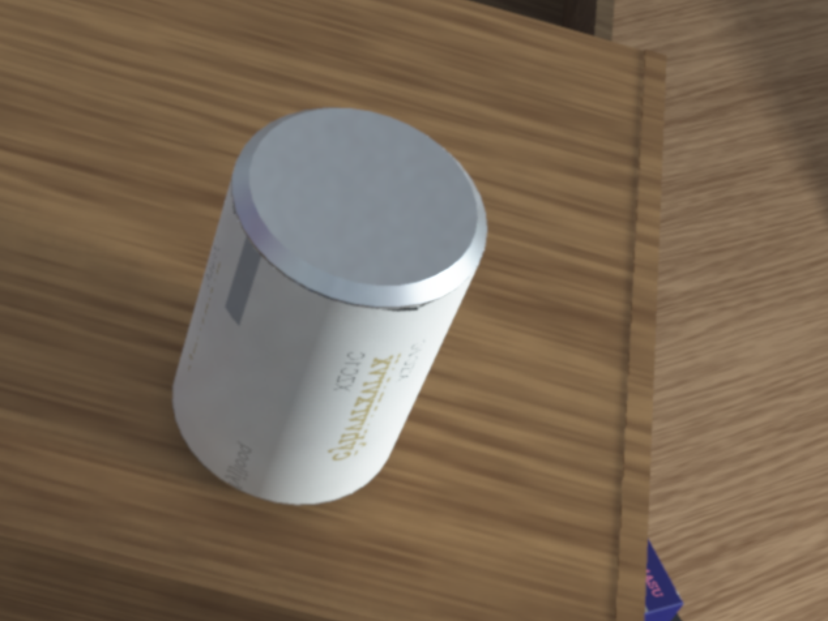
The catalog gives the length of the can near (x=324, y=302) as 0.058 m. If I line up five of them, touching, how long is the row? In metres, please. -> That would be 0.29 m.
